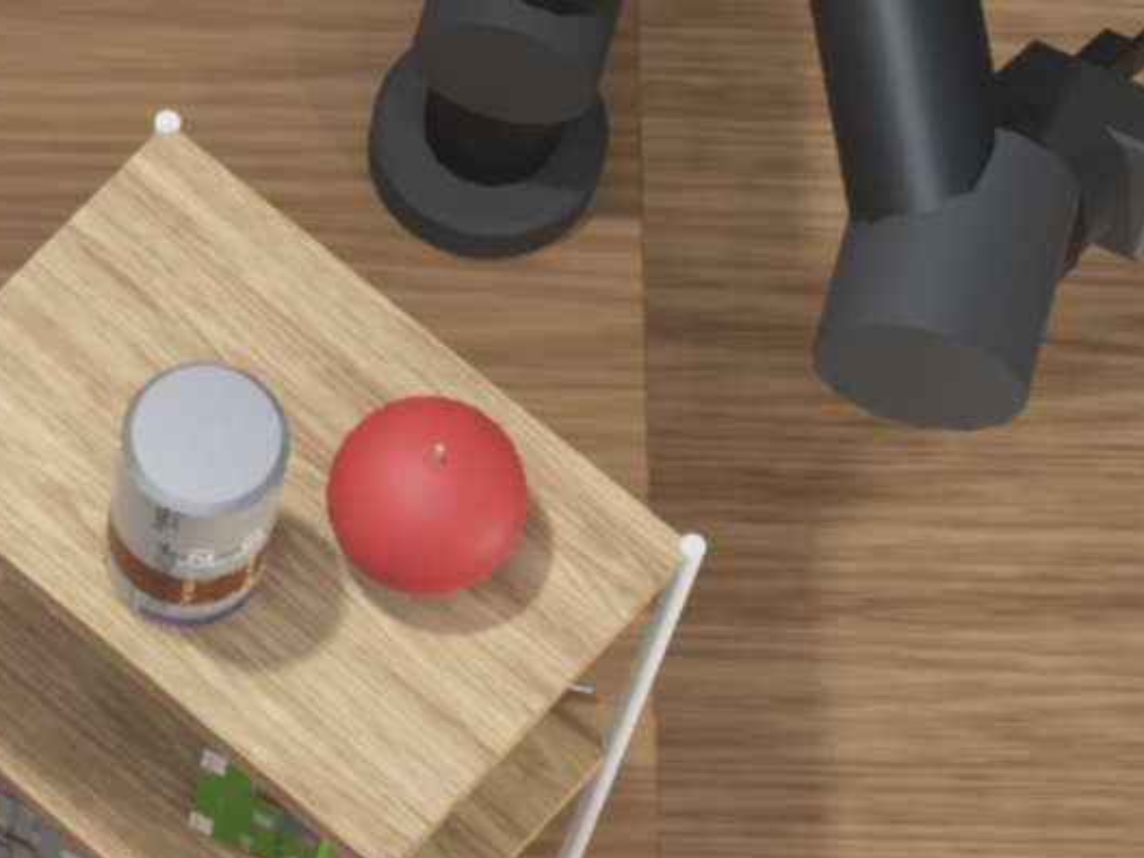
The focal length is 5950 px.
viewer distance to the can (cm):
230
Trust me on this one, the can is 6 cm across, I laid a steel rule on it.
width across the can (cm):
6
